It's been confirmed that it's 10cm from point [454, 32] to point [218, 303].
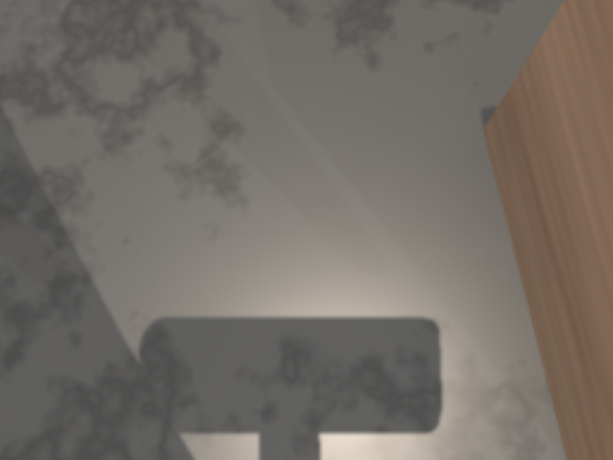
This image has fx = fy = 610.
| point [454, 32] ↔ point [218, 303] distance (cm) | 10 |
